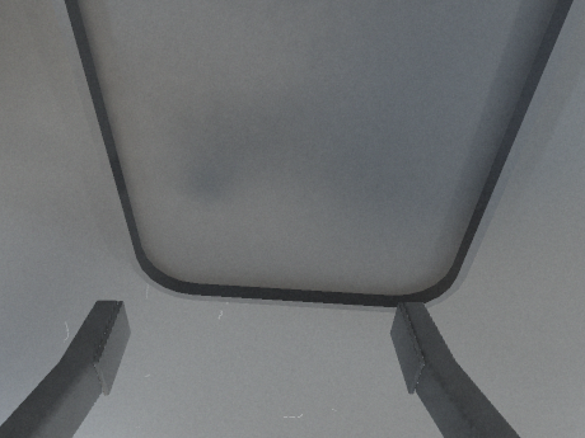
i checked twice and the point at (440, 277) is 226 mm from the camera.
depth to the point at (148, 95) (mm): 166
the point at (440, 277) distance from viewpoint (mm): 226
